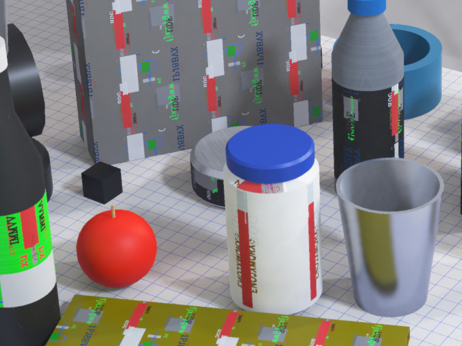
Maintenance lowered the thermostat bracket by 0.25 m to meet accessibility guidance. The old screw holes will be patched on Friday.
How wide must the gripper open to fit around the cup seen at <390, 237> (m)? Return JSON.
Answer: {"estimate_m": 0.07}
